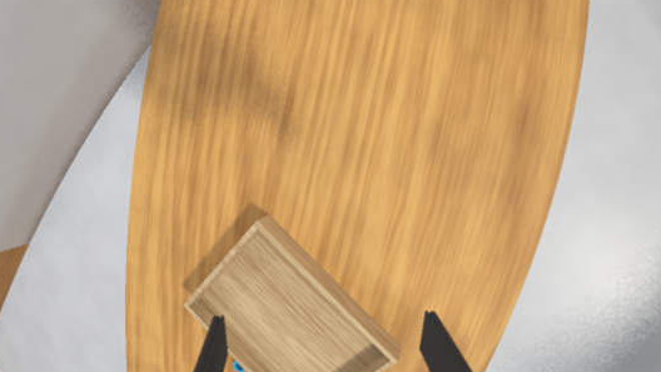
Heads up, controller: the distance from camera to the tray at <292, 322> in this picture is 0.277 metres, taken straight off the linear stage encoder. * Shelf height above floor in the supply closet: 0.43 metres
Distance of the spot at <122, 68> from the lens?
That's 0.541 metres.
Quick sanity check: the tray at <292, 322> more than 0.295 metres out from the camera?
nope
